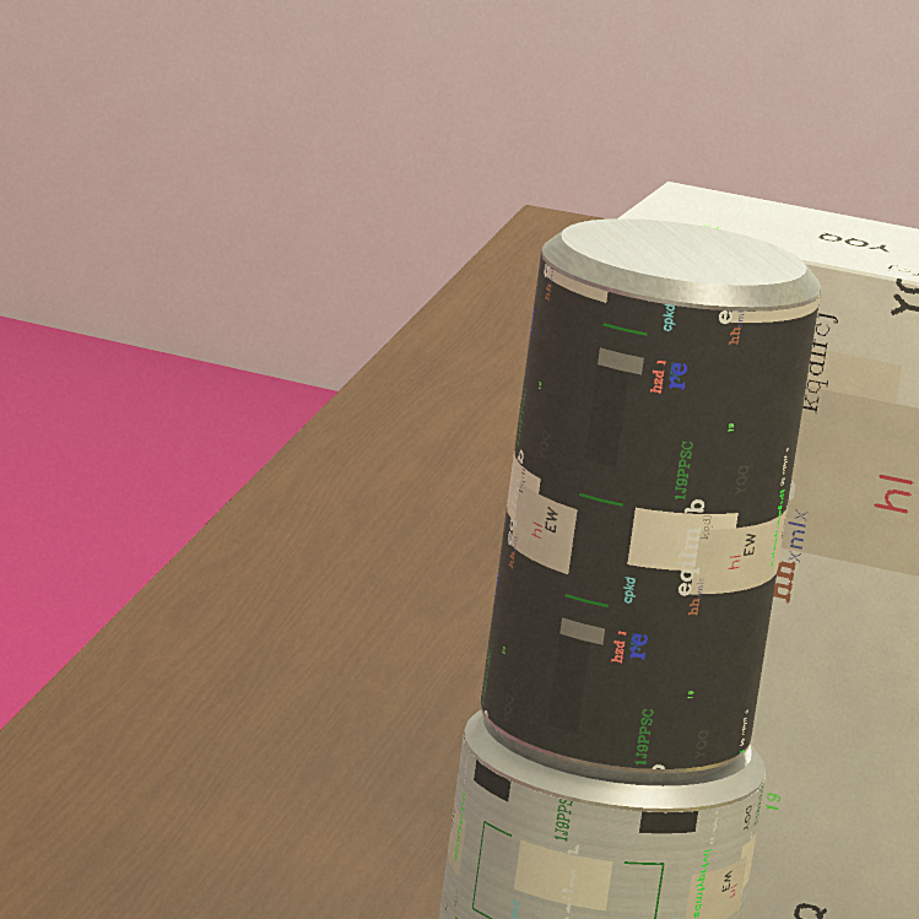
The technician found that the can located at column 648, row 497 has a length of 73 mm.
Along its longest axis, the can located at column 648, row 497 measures 73 mm.
